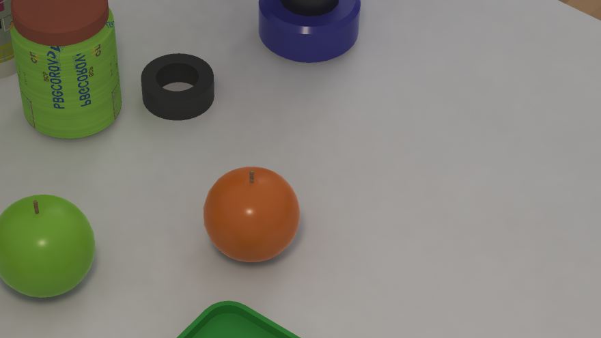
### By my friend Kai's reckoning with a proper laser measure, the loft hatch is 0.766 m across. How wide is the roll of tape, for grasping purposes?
roughly 0.053 m

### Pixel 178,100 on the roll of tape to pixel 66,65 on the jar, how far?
roughly 0.096 m

